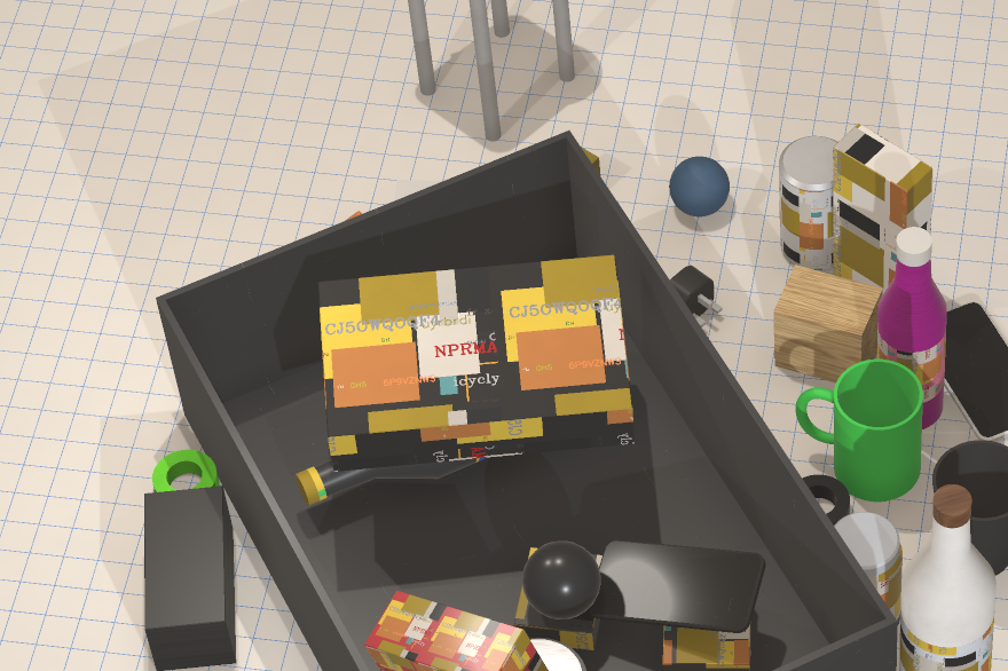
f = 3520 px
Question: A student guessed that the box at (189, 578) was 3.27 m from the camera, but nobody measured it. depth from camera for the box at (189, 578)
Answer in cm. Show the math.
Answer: Actual size ≈ 15.6 cm
Opposite edges: (186, 489), (191, 666)
Apparent size = √((191 - 186)² + (666 - 489)²) = 177 px
Depth = focal length · actual size / apparent size = 3520 · 15.6 / 177 = 310.2 cm
